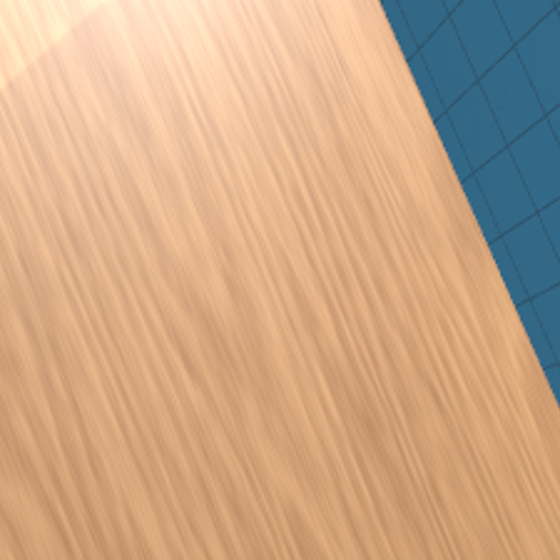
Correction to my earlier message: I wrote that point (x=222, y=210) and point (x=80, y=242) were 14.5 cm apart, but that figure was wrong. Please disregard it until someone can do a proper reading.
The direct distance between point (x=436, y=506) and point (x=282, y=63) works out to 17.4 cm.
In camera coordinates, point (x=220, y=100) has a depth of 44.9 cm.
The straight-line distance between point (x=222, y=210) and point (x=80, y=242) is 5.4 cm.
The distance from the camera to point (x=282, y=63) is 46.1 cm.
